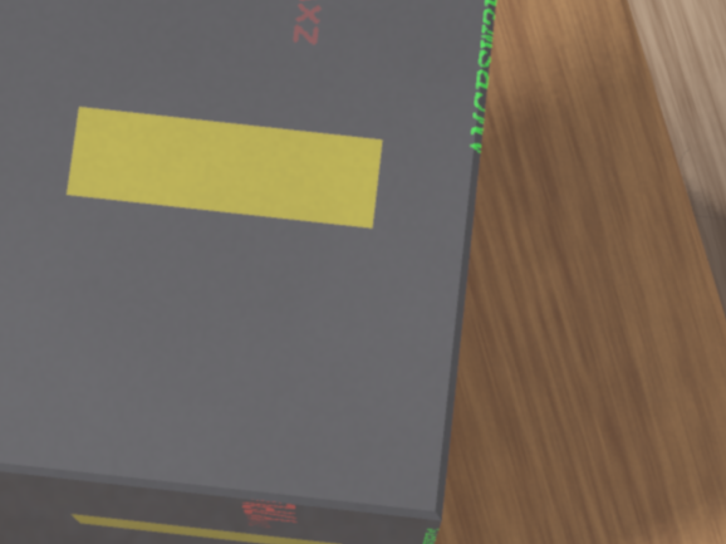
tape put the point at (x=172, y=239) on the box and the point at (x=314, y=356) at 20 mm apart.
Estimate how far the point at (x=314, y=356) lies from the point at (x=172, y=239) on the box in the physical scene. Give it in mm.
The stated value is 20 mm.
